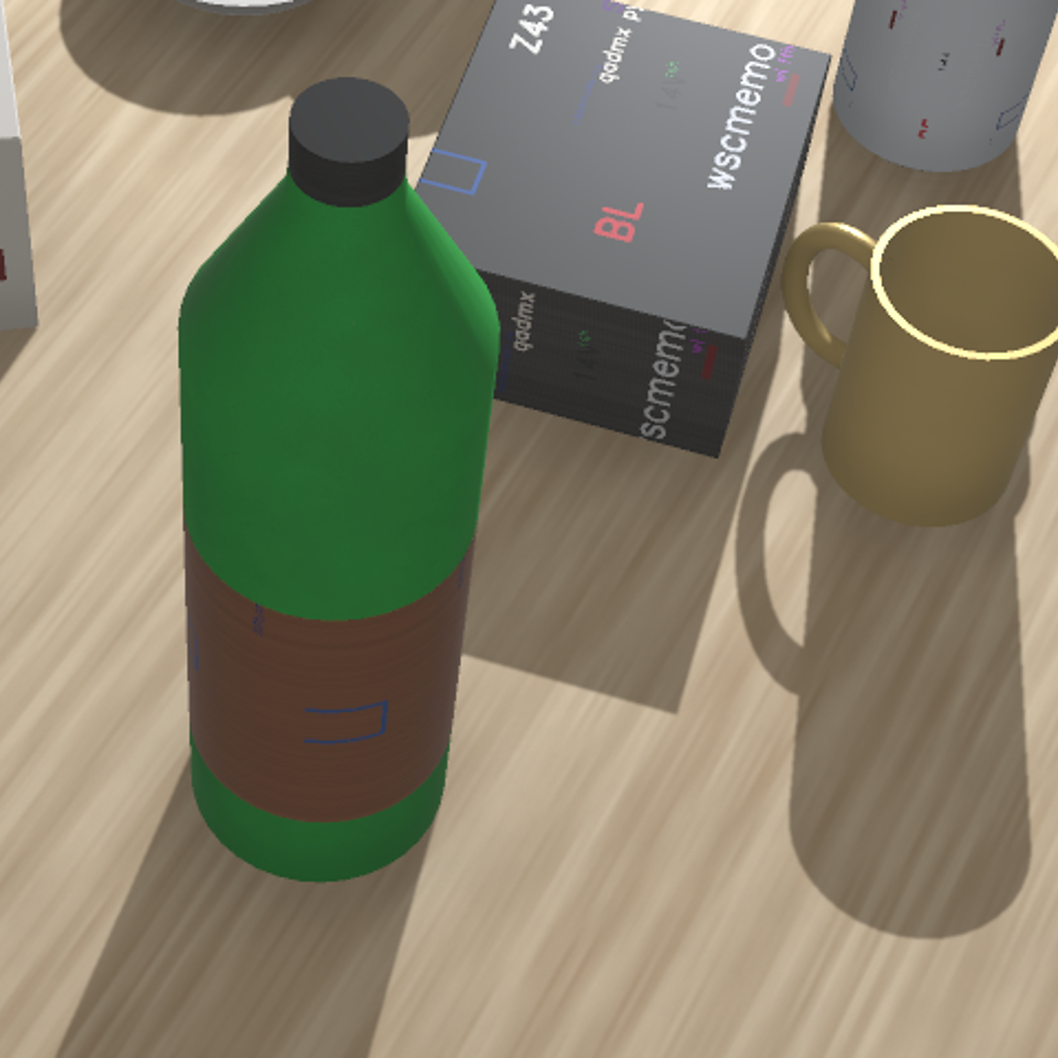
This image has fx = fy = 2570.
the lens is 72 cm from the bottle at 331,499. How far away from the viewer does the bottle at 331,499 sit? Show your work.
Distance from the camera ≈ 72.0 cm (given)
So the depth is 72.0 cm.
